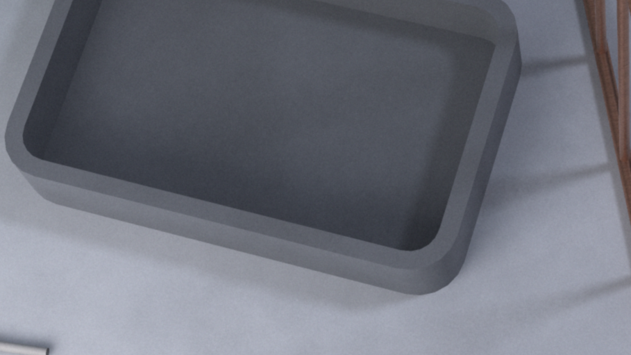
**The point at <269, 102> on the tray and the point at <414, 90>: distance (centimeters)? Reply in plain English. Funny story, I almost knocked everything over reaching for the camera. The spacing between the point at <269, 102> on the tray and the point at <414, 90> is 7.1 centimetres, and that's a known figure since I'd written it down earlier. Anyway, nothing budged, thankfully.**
Measured in 3D, the distance from the point at <269, 102> on the tray to the point at <414, 90> is 7.1 centimetres.

